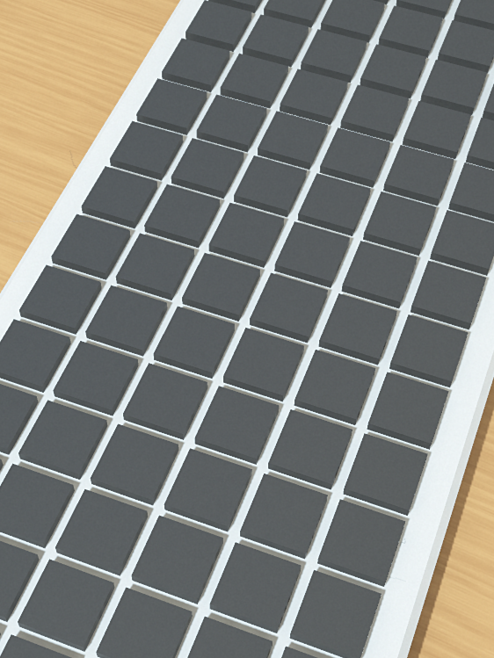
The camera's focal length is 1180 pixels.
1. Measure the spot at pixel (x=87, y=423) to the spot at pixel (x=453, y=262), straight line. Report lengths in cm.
10.8
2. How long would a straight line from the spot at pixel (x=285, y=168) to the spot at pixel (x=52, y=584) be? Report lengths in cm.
13.7
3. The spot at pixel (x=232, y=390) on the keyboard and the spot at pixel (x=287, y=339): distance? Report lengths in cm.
2.3
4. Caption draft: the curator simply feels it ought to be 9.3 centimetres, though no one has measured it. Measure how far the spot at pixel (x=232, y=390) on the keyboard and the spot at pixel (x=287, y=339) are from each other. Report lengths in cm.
2.3
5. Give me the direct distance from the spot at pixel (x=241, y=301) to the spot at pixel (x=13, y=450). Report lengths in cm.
7
